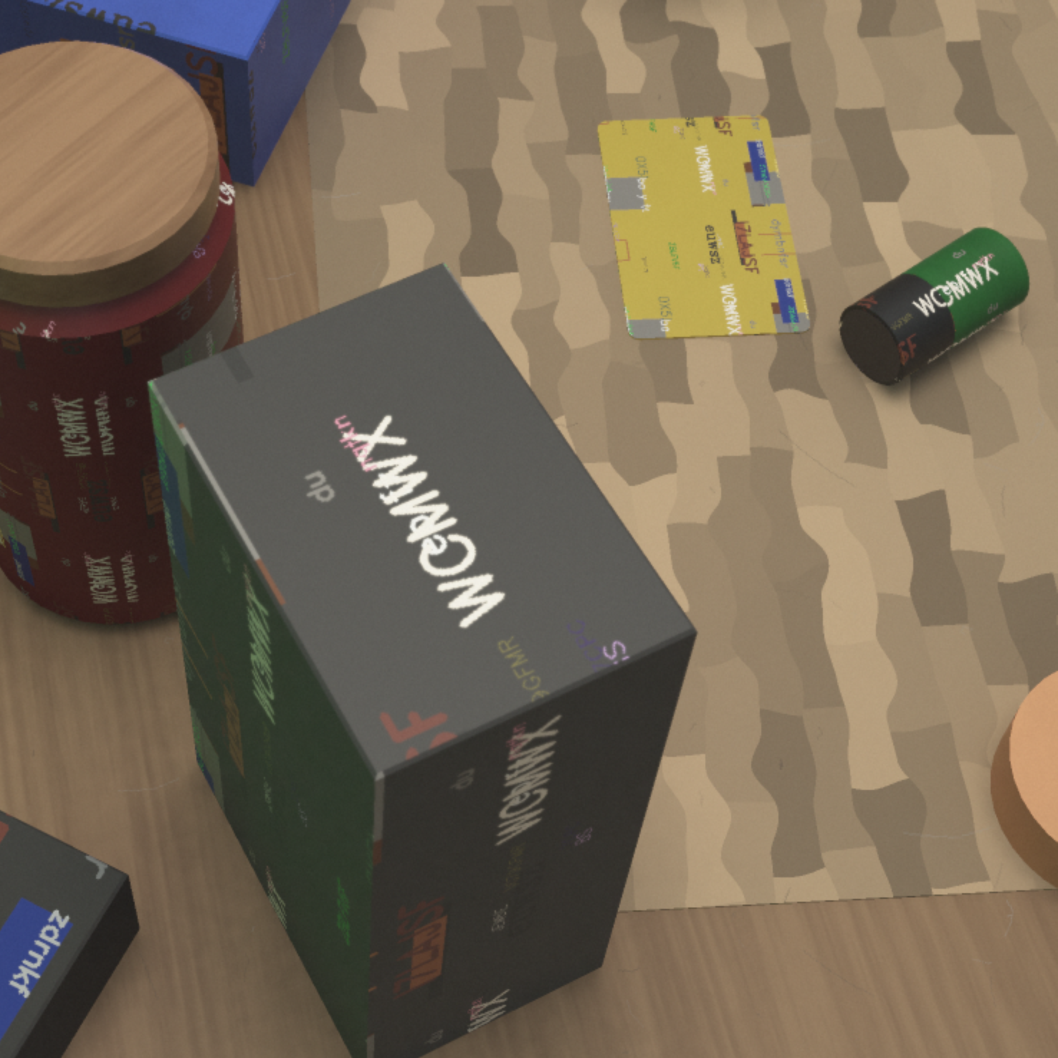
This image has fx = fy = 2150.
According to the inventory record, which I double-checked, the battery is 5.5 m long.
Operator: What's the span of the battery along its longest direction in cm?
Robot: Roughly 5.5 cm. The 5.5 m figure must have the wrong number or unit.
